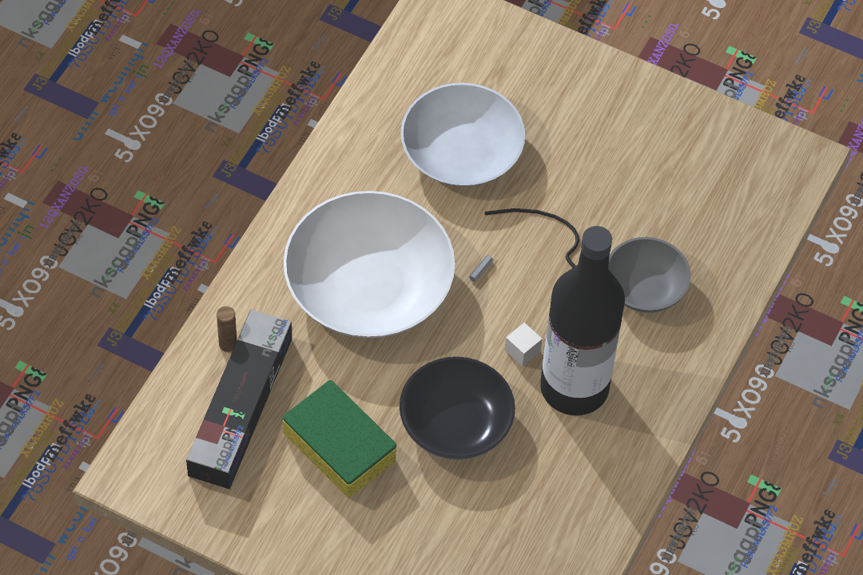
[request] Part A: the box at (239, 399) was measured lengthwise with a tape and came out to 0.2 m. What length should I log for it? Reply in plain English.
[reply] According to the information above, 0.2 m.
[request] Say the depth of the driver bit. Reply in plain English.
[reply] That's 2.98 m.
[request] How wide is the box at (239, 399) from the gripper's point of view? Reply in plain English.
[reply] 0.05 m wide.
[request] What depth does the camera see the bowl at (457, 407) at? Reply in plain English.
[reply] The depth is 2.89 m.
